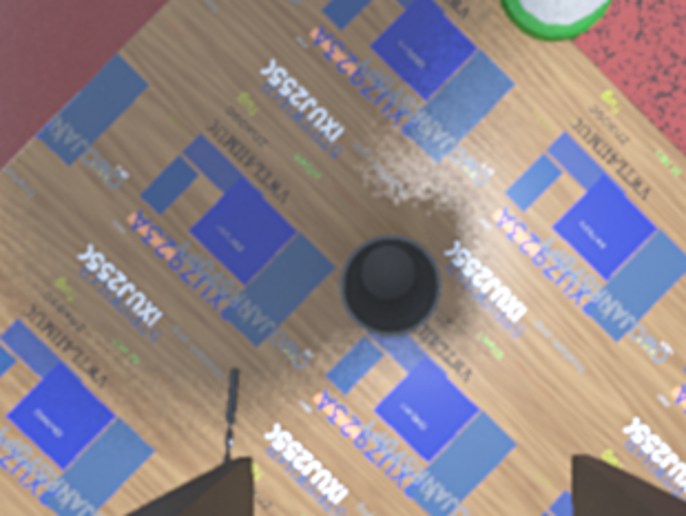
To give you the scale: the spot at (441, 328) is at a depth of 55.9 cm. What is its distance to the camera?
55.9 cm
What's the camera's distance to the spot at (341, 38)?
Around 54 cm
